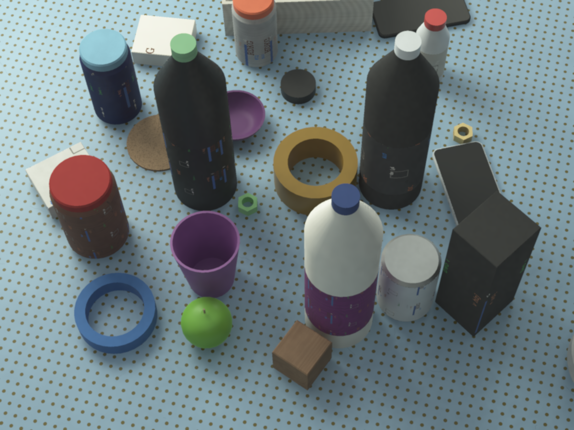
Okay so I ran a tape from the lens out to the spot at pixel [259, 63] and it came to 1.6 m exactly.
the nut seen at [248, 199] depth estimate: 1.49 m
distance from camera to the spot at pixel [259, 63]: 1.6 m
